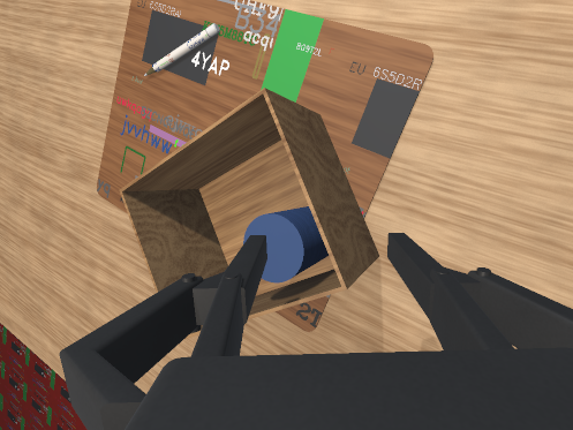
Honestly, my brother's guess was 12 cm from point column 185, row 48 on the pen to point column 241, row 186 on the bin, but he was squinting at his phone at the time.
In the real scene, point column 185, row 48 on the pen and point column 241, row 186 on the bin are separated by 15 cm, point to point.
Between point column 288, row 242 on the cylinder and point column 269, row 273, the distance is 3 cm.
